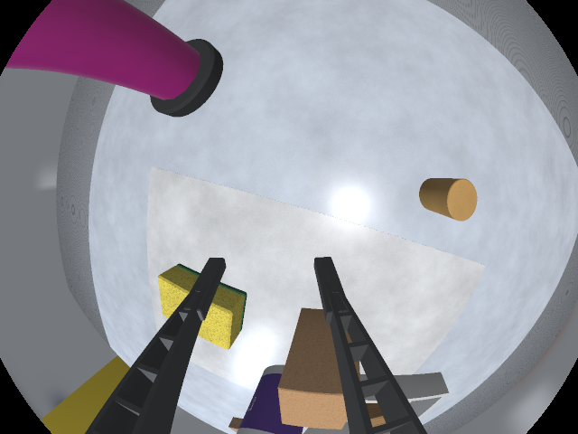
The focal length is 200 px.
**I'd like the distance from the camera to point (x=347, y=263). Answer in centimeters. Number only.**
16.3

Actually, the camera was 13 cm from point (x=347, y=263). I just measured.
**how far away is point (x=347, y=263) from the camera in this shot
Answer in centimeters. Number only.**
13

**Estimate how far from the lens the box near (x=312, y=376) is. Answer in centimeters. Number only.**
7.9

